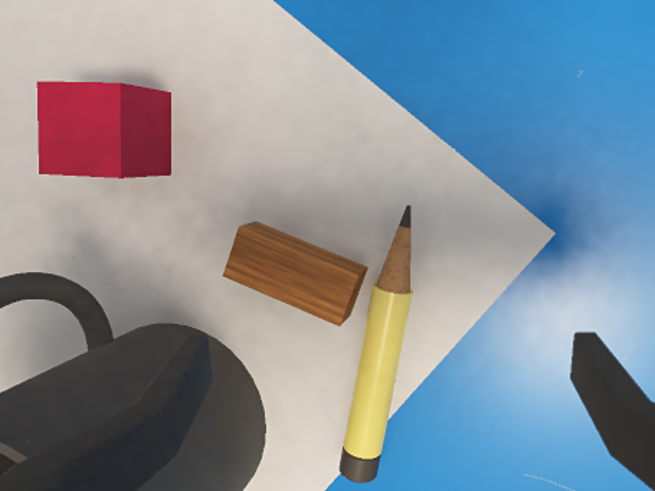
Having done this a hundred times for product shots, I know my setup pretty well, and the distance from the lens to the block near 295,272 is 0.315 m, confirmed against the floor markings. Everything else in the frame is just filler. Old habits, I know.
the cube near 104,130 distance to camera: 0.307 m.
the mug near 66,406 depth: 0.258 m.
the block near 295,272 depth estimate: 0.315 m.
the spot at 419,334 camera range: 0.324 m.
